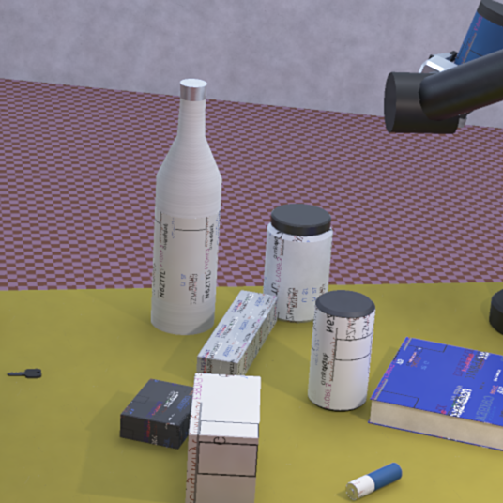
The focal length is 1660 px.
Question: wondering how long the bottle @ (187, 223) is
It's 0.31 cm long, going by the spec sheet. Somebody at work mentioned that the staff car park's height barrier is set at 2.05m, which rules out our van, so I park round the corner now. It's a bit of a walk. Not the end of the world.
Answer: I think there's been a mix-up: it looks like 0.31m, not 0.31 cm.

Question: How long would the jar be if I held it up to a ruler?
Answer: 0.15m.

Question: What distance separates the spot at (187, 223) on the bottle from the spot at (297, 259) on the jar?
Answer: 0.15m.

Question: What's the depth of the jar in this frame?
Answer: 1.99m.

